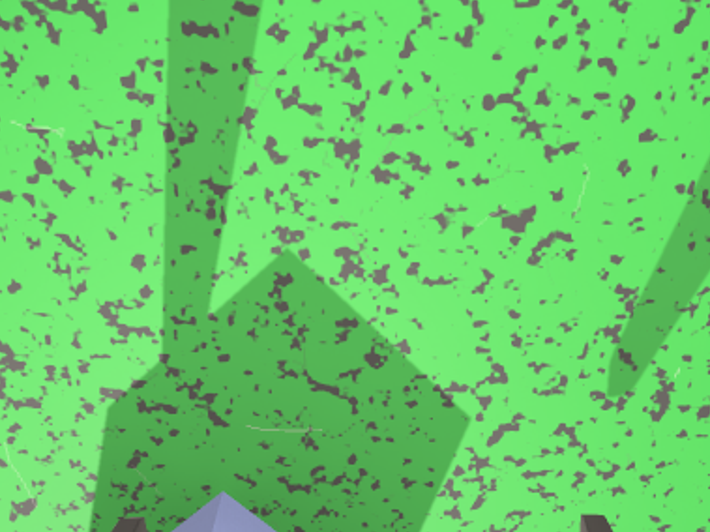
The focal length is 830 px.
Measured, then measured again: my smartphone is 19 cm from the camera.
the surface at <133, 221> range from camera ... 13.1 cm.
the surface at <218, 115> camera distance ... 12.3 cm.
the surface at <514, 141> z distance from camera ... 12.3 cm.
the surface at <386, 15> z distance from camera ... 11.6 cm.
